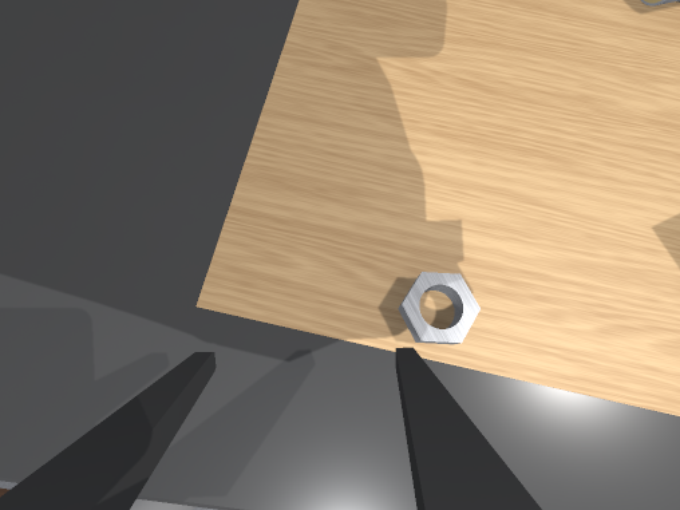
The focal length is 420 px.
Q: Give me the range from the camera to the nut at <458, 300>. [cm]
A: 20 cm
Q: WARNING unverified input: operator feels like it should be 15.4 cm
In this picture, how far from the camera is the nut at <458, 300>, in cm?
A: 20 cm
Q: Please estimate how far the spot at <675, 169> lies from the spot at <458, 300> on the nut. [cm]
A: 15.5 cm
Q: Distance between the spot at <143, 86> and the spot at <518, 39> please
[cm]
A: 23.1 cm
